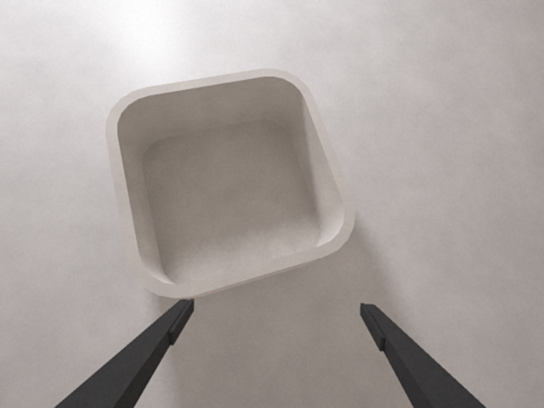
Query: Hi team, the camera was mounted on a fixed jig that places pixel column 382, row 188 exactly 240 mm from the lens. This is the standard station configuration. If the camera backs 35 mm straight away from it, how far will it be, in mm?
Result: 275 mm.
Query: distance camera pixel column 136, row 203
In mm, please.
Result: 175 mm.
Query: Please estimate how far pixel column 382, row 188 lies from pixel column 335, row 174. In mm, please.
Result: 78 mm.
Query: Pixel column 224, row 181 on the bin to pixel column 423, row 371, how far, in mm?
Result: 182 mm.
